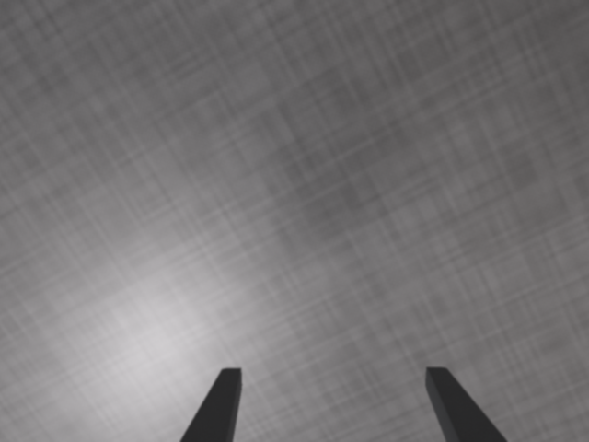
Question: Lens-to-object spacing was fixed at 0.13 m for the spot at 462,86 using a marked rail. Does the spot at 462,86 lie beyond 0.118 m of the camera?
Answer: Yep.

